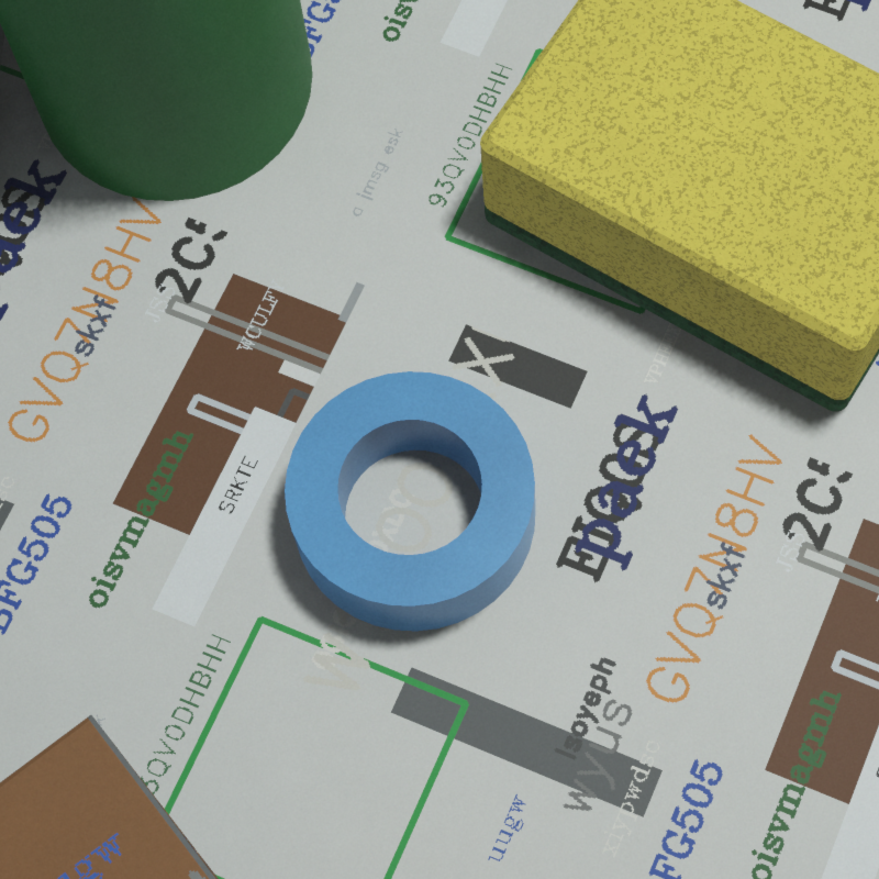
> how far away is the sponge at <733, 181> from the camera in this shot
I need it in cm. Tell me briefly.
Around 49.9 cm.
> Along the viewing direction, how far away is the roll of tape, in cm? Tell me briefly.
Approximately 50.2 cm.
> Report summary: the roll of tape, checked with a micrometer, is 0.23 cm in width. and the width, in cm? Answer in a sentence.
About 5.5 cm, going by the photo. Is 0.23 cm a typo?
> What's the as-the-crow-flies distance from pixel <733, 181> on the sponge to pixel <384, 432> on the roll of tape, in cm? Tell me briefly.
About 9.7 cm, straight-line.
